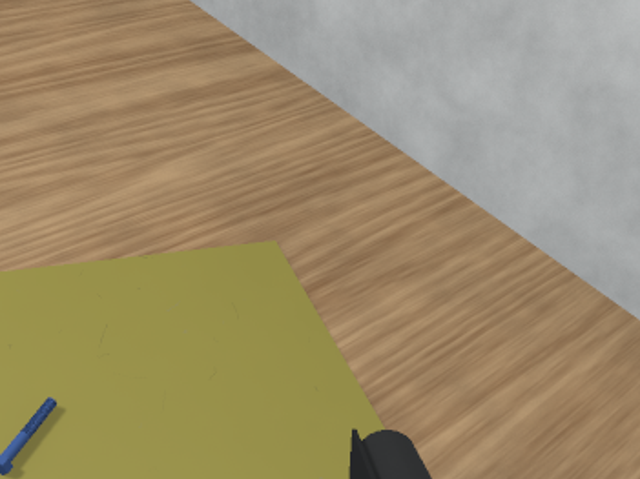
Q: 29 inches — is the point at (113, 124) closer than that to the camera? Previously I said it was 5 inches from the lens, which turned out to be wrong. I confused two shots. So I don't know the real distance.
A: Yes.
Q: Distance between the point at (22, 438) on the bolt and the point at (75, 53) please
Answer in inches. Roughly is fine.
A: 13 inches.
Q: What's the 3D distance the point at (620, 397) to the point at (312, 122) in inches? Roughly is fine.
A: 10 inches.
